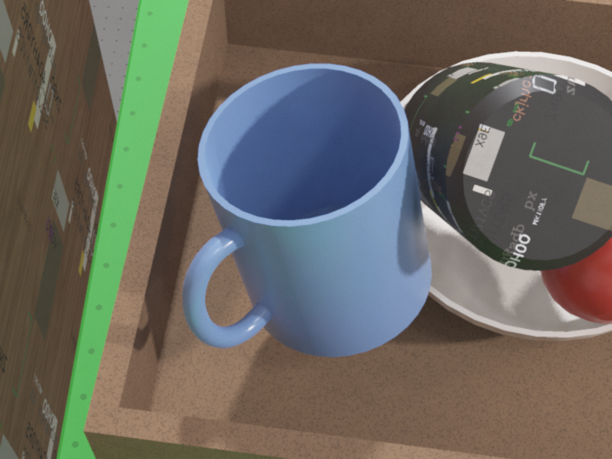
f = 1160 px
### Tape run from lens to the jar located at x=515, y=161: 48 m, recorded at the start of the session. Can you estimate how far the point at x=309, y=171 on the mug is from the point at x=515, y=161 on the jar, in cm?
about 13.2cm

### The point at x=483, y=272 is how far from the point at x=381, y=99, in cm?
about 16.5cm

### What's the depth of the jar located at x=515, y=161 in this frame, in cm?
That 48 m doesn't fit this picture. I'd estimate 47.7cm.

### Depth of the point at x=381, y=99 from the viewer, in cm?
about 51.3cm

